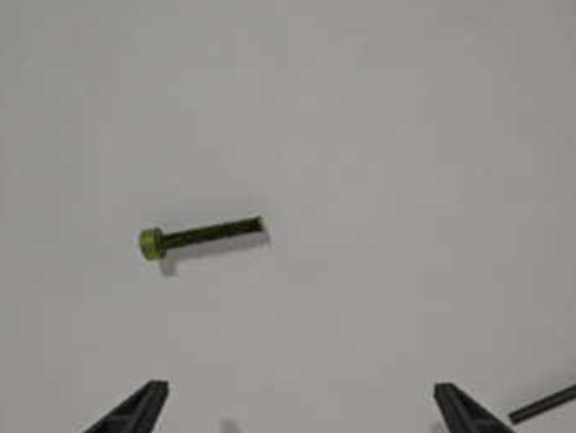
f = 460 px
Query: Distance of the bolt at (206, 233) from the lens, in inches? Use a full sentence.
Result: The distance between the lens and the bolt at (206, 233) is 6.2 inches.
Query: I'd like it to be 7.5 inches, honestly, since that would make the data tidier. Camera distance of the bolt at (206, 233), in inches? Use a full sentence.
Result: In camera coordinates, the bolt at (206, 233) has a depth of 6.2 inches.
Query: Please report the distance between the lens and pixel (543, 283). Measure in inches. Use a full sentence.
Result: Measured from the camera, pixel (543, 283) is 6.5 inches away.
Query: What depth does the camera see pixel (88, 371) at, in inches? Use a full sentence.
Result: The distance from the camera to pixel (88, 371) is 7.2 inches.
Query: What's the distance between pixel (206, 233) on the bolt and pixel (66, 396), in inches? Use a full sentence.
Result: Taking depth into account, pixel (206, 233) on the bolt and pixel (66, 396) are 3.9 inches apart.
